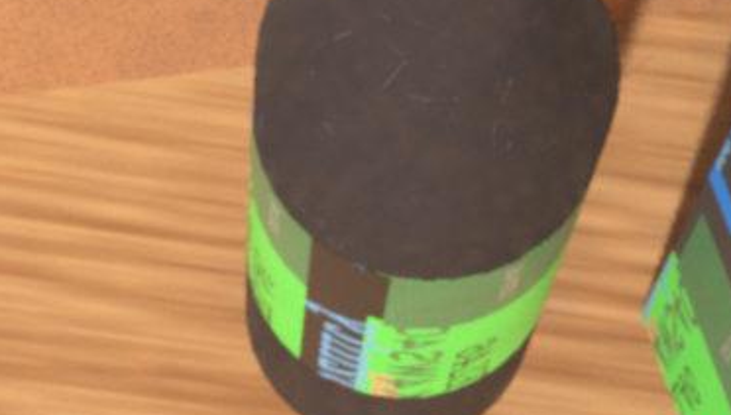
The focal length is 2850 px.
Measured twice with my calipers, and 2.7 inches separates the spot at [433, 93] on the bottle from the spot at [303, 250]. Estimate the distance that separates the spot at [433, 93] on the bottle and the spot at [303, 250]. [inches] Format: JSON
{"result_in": 2.7}

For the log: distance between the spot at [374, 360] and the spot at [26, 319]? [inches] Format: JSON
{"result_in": 3.8}

